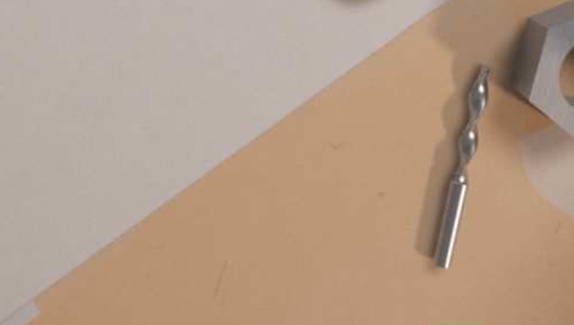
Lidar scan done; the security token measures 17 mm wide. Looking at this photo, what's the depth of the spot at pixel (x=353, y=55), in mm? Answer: 227
